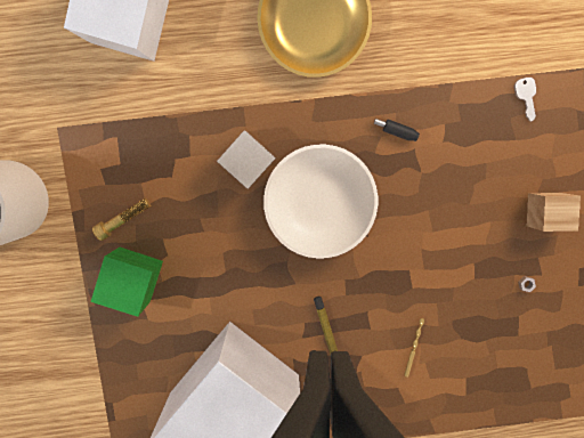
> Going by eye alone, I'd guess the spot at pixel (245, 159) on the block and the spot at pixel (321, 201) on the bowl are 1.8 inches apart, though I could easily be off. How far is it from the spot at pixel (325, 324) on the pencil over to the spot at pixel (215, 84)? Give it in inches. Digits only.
9.7
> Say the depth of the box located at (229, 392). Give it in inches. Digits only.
16
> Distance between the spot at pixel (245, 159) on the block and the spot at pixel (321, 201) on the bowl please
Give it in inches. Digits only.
3.3
